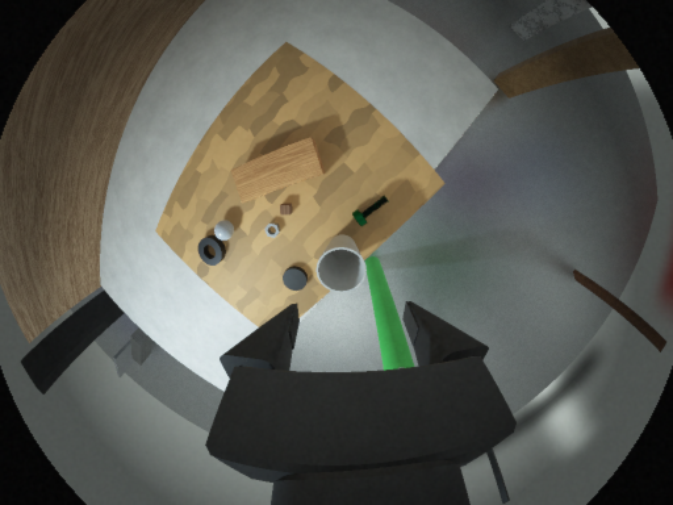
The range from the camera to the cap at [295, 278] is 0.43 meters.
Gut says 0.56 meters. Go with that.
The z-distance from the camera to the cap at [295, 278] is 0.43 meters.
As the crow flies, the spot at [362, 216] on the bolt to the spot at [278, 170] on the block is 0.158 meters.
